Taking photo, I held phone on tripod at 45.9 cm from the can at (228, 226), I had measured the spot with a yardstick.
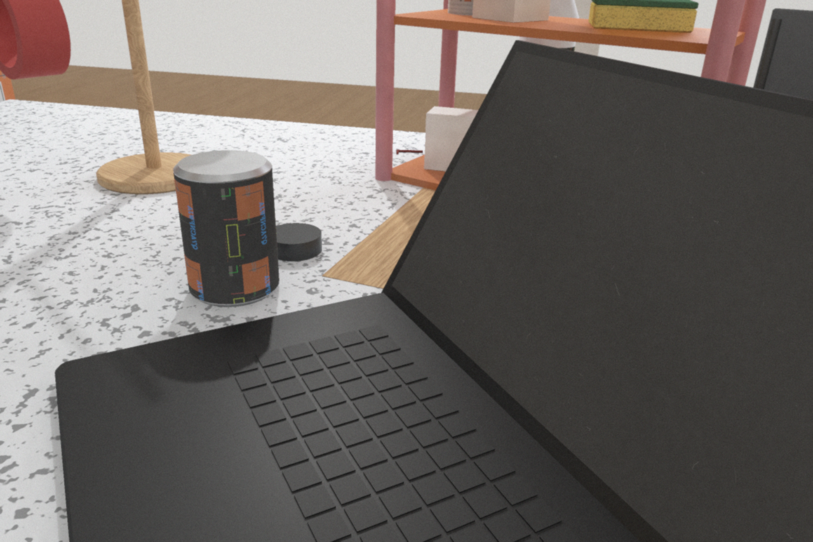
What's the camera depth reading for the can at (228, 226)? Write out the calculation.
Depth ≈ 45.9 cm (given)
Answer: 45.9 cm
